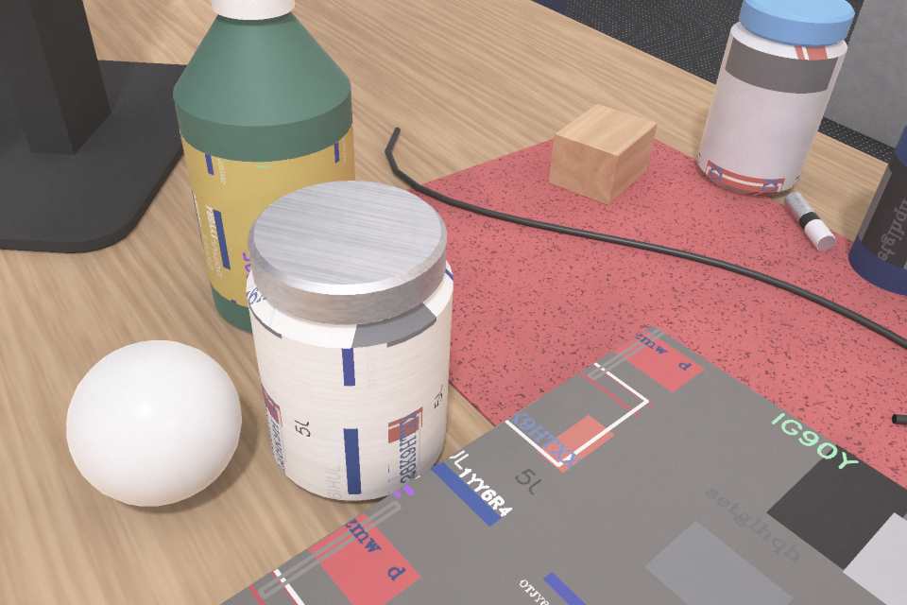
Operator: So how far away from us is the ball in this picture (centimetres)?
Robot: Looks like 24.4 centimetres.
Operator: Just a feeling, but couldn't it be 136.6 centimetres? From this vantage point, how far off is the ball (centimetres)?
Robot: The camera is 24.4 centimetres from the ball.
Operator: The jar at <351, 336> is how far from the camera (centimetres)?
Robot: It's roughly 23 centimetres from the lens.
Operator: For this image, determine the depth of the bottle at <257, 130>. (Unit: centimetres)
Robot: Roughly 28.5 centimetres from the viewpoint.
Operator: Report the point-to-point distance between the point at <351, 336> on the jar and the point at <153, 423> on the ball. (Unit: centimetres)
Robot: Approximately 7.1 centimetres.
